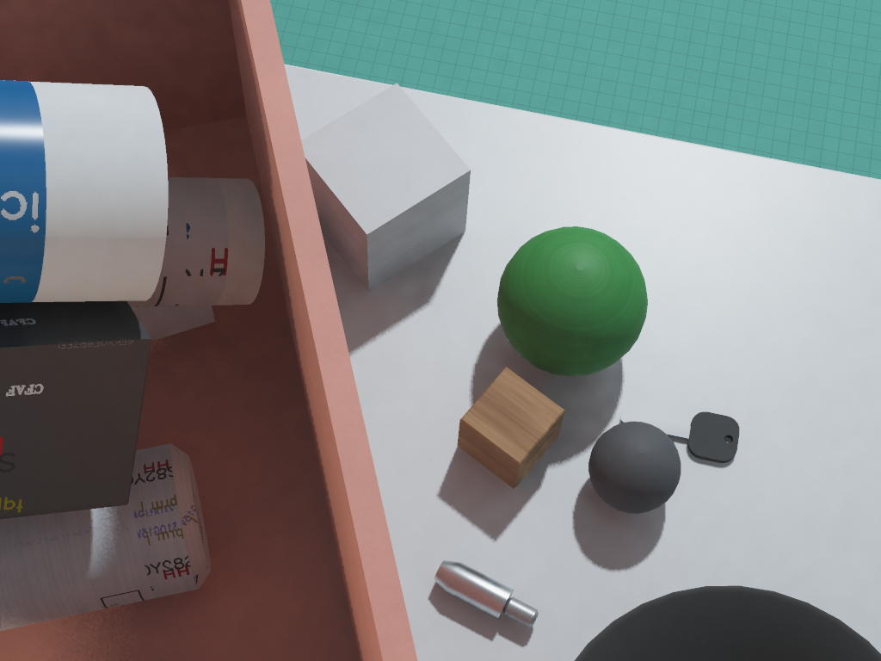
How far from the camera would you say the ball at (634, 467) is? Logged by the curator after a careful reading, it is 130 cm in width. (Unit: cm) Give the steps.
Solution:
130 cm can't be right, so I'll go by the picture.
Real span ≈ 3.9 cm
Edges: (594, 487), (675, 447)
Span in pixels = sqrt((675 - 594)^2 + (487 - 447)^2) = 90 px
Focal length ≈ 1570 px
Depth = focal length * real span / span in pixels = 1570 * 3.9 / 90 = 68.0 cm
